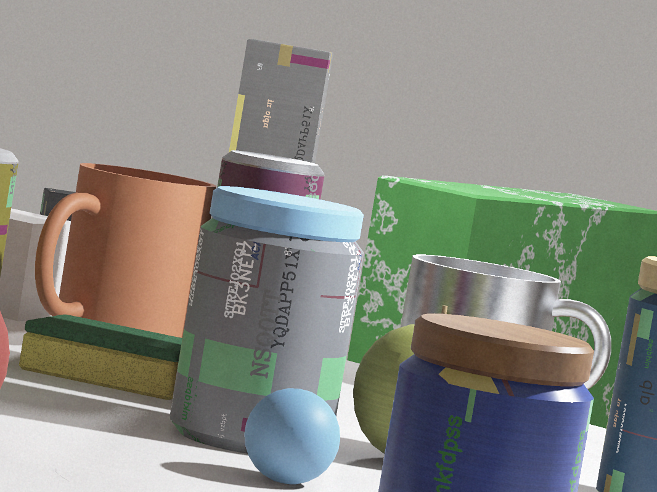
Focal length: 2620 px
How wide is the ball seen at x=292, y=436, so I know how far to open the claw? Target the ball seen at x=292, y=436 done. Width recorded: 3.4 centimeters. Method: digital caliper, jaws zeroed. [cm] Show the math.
Physical size = 3.4 cm (as stated)
No estimate is needed, so the answer is 3.4 cm.
